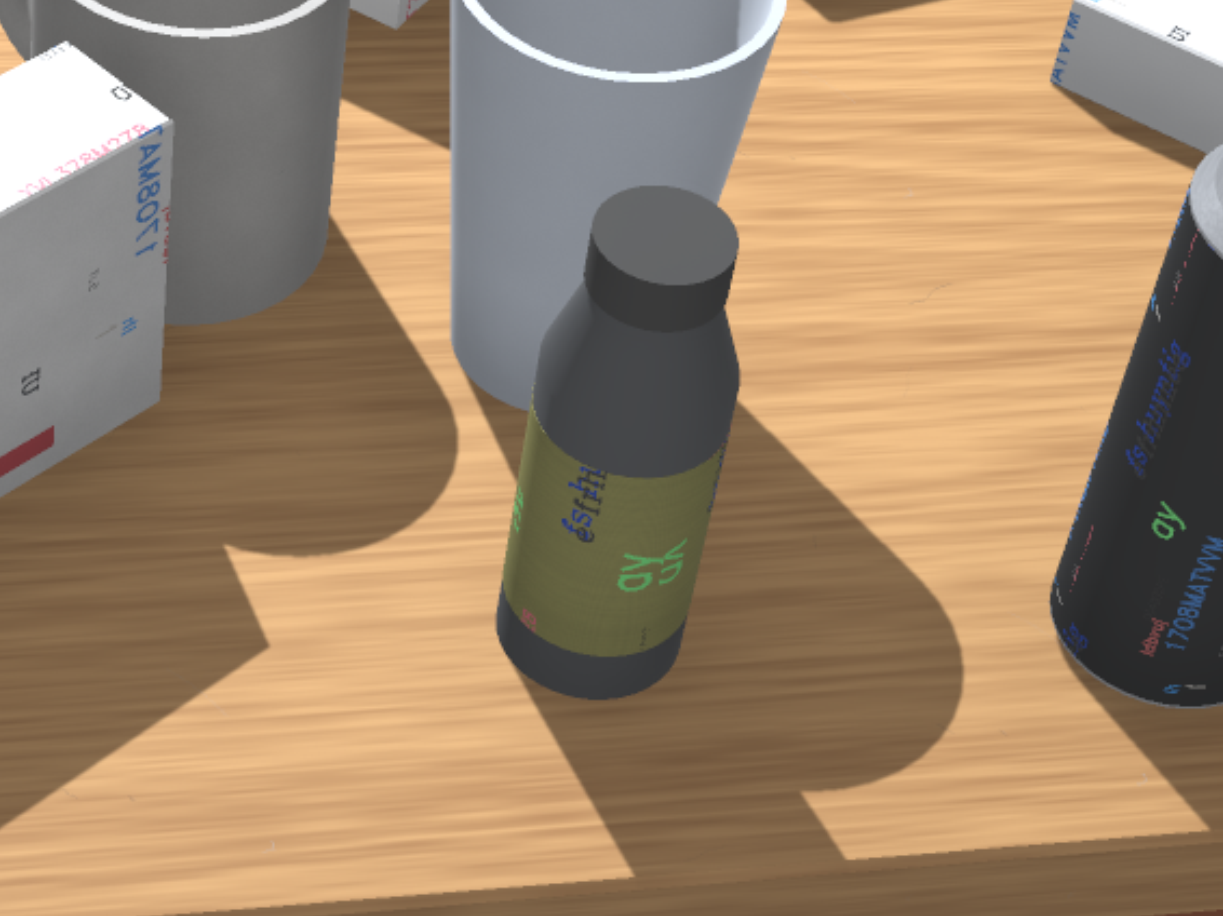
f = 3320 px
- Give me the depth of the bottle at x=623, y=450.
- 68.6 centimetres
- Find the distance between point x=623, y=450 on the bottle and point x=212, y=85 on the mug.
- 14.4 centimetres
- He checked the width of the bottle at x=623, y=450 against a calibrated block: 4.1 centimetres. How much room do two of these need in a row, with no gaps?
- 8.2 centimetres
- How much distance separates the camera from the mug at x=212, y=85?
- 75.8 centimetres
